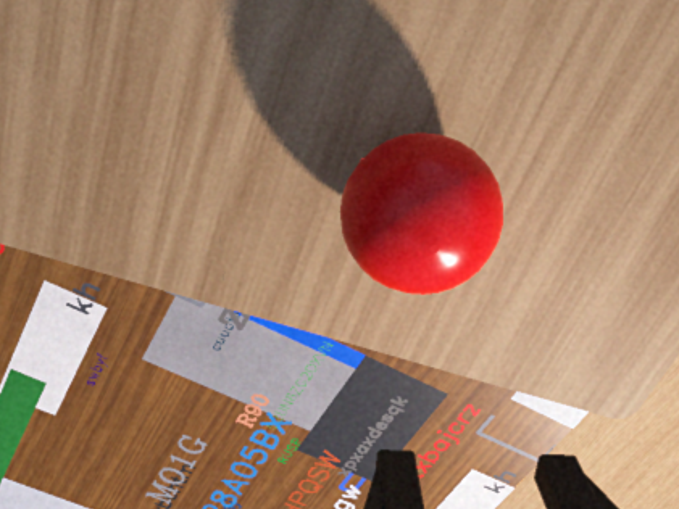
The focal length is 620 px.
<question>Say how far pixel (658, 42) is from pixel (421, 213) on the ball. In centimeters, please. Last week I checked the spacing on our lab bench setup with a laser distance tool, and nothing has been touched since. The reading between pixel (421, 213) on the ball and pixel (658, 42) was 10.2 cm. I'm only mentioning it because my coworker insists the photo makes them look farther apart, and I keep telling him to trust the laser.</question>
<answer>10.2 cm.</answer>
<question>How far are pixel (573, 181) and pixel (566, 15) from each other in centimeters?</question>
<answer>Roughly 5.6 cm.</answer>
